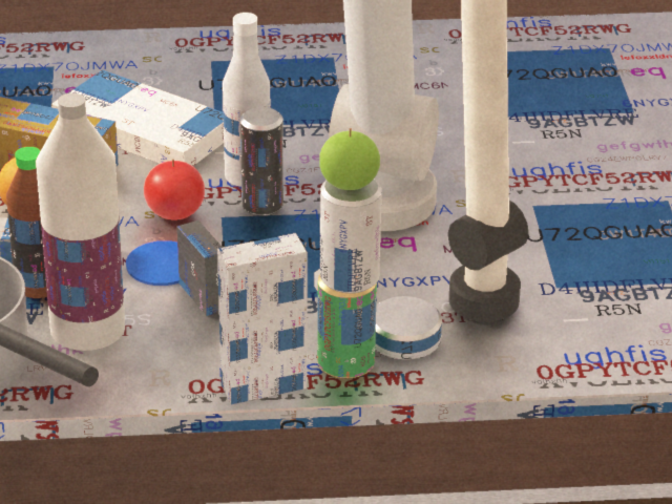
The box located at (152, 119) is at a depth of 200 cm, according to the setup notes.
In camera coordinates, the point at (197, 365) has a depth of 172 cm.
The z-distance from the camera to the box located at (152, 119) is 200 cm.
